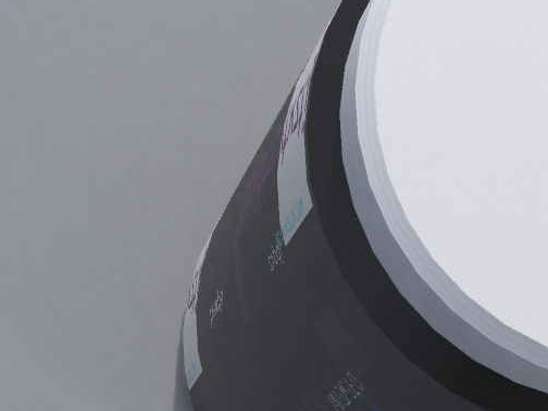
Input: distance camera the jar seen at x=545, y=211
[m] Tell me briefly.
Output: 0.387 m, roughly.
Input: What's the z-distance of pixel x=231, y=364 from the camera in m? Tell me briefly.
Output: Estimated at 0.484 m.
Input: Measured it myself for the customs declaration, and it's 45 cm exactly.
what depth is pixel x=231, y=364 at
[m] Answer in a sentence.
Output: The camera is 0.45 m from pixel x=231, y=364.
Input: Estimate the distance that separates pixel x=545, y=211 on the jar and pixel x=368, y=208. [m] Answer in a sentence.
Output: I get 0.02 m.
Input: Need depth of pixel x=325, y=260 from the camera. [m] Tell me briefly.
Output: 0.378 m.
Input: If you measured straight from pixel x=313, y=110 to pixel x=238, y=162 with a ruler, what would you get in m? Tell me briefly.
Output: Straight line: 0.127 m.
